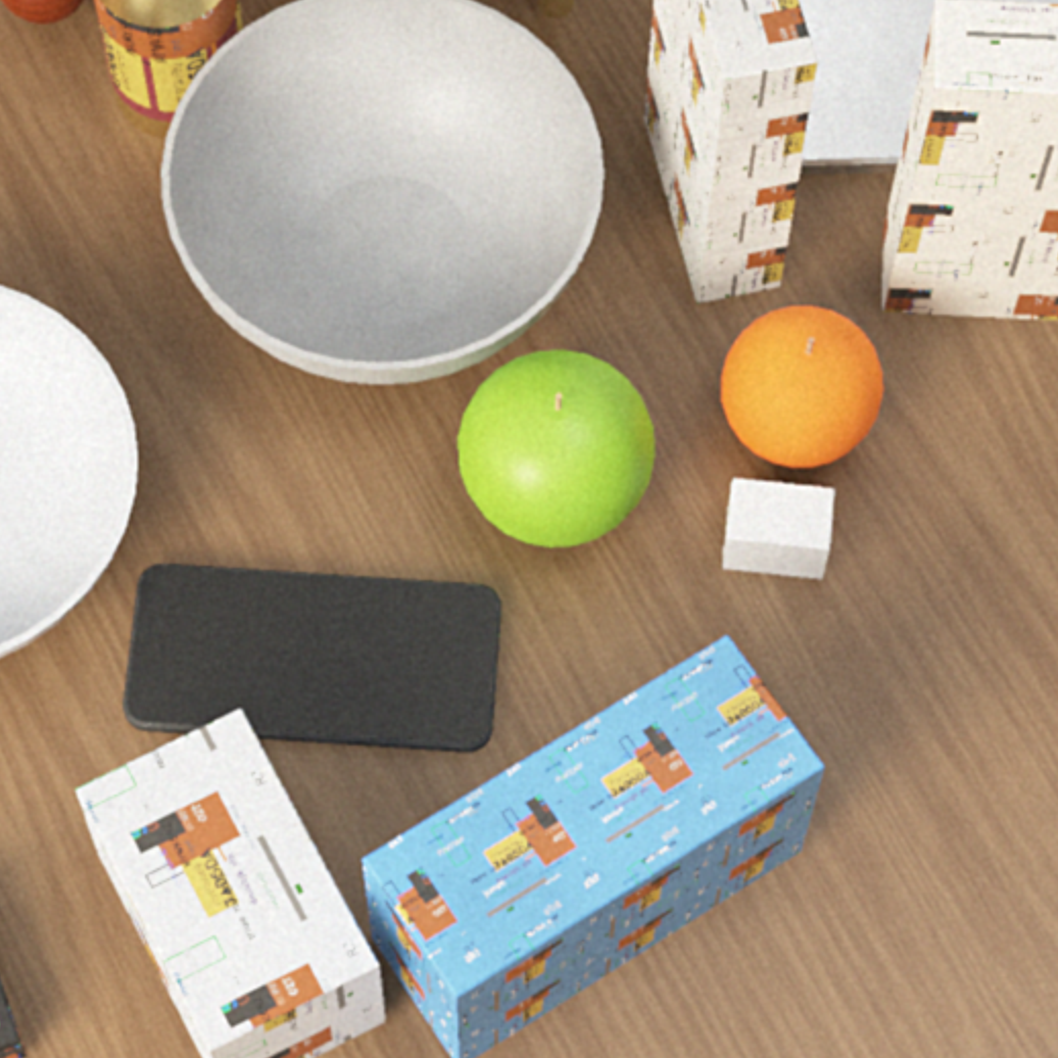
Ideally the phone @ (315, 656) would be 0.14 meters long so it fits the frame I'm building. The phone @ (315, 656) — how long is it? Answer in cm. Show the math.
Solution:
Depth ≈ 130.8 cm
Endpoints: (128, 645), (497, 669)
Apparent size = sqrt((497 - 128)^2 + (669 - 645)^2) = 370 px
Focal length ≈ 3190 px
Actual size = depth * apparent size / focal length = 130.8 * 370 / 3190 = 15.2 cm
